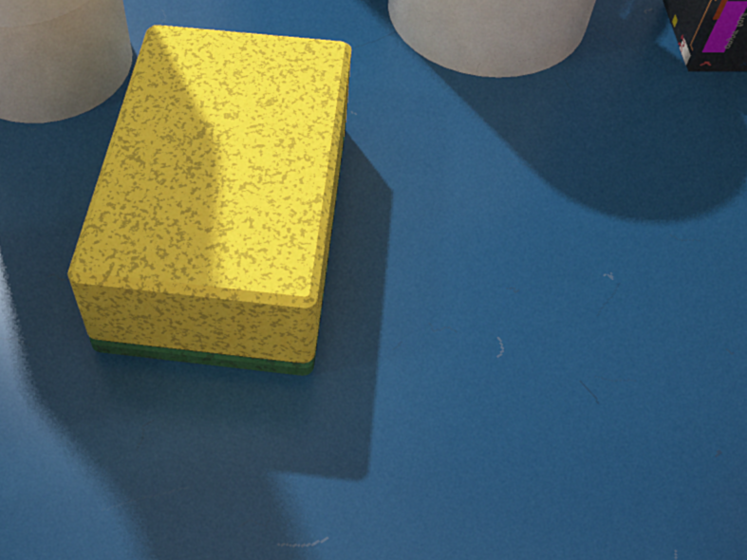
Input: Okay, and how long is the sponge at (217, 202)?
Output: 10 cm
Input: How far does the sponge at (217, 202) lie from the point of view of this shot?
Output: 24.2 cm
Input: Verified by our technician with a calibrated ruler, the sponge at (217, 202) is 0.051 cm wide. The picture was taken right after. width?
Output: It looks closer to 6.3 cm, so I'd double-check that 0.051 cm.
